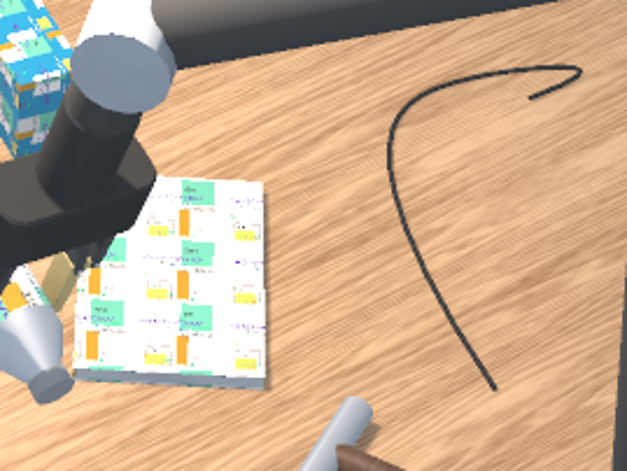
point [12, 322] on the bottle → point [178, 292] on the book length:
1.3 ft
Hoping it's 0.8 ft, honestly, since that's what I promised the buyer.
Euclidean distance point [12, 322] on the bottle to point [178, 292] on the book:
1.3 ft
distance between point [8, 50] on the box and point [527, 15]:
1.7 ft
